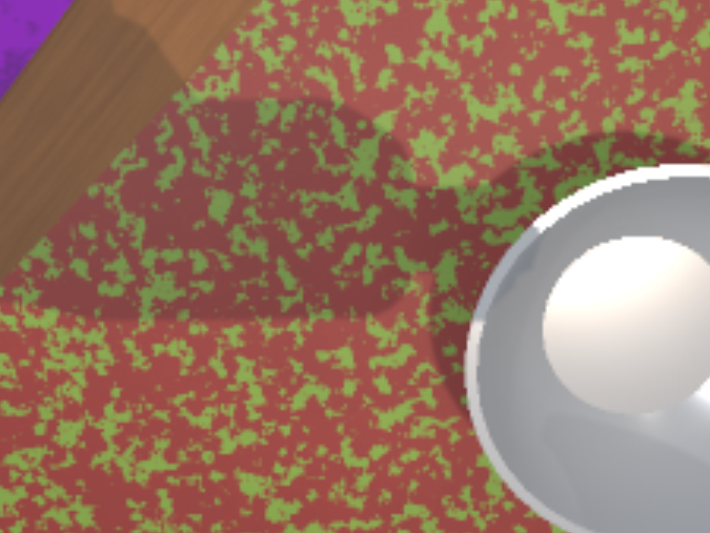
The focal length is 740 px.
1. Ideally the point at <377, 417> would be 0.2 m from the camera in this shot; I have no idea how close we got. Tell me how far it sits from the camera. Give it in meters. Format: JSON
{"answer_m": 0.236}
